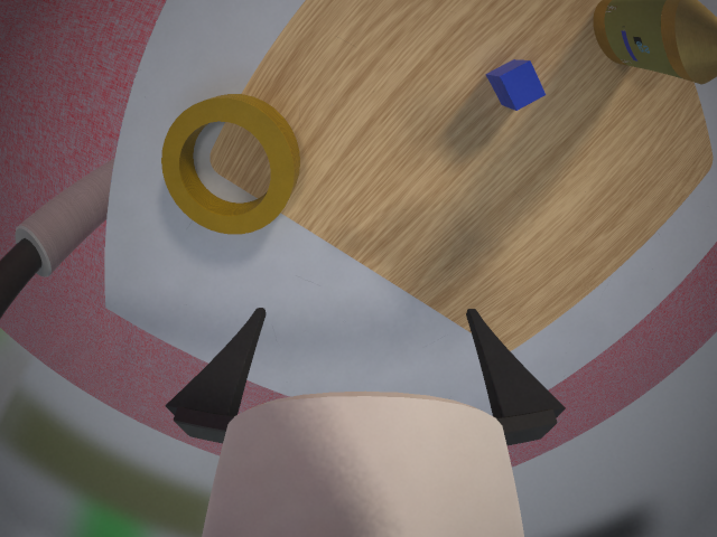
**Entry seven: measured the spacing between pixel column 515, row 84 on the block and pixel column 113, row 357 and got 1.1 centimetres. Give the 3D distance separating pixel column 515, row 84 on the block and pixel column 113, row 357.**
I think there's been a mix-up: it looks like 298.1 centimetres, not 1.1 centimetres.

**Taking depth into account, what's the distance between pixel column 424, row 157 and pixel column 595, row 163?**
16.4 centimetres

